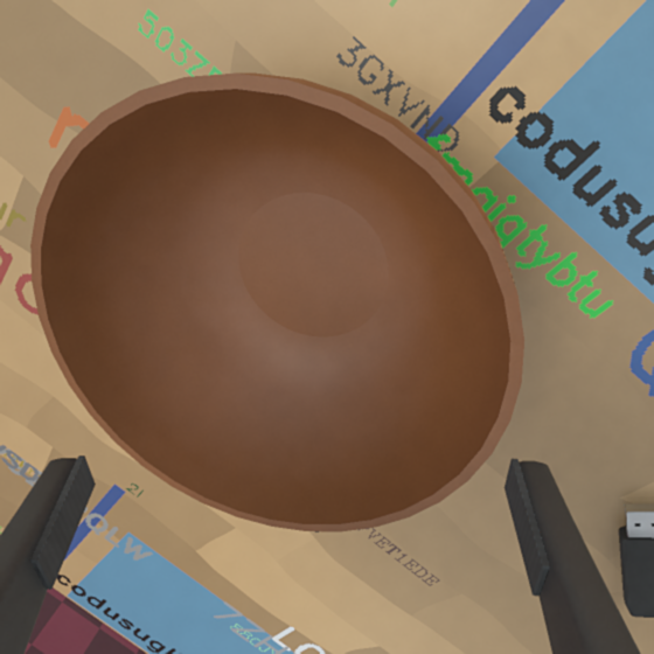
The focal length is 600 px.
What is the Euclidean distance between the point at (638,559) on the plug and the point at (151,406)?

7.1 in

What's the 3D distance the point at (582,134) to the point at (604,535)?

5.8 in

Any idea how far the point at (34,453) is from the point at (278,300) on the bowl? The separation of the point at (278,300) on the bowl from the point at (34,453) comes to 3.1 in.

3.1 in

